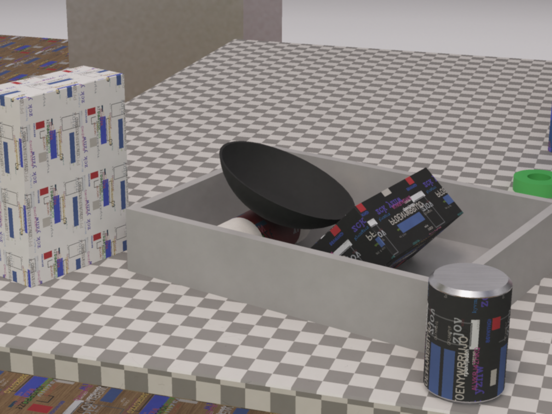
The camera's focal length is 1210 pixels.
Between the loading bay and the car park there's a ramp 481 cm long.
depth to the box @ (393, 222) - 126 cm
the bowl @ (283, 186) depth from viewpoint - 142 cm
